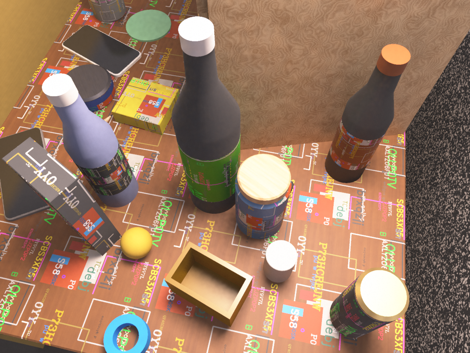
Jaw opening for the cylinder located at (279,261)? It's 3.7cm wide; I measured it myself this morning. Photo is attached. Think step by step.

Real size ≈ 3.7 cm, as given
Answer: 3.7 cm
